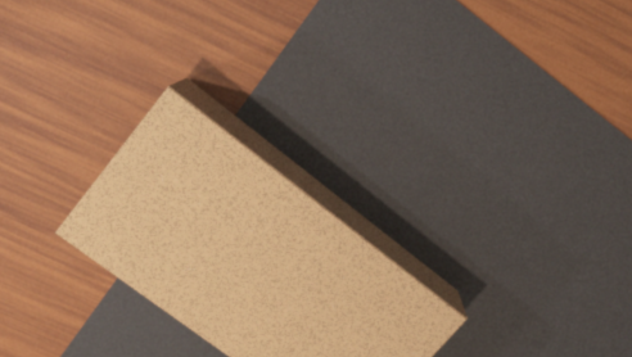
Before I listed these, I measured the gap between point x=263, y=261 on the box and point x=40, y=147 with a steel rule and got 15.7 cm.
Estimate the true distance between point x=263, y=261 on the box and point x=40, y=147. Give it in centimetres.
15.7
